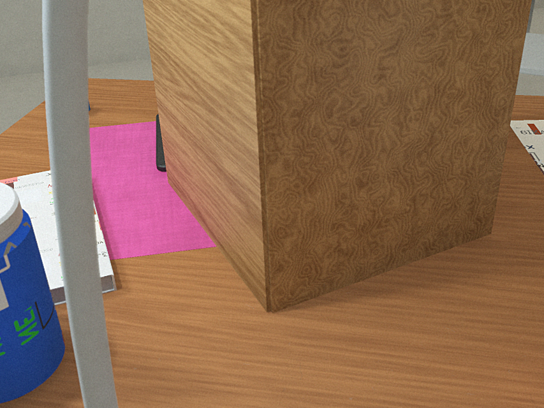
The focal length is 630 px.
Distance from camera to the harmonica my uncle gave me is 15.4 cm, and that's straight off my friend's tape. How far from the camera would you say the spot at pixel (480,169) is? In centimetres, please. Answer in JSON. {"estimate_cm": 52.5}
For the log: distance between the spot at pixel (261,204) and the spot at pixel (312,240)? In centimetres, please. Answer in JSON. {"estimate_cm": 5.8}
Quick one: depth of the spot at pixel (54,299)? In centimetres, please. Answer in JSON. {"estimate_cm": 50.7}
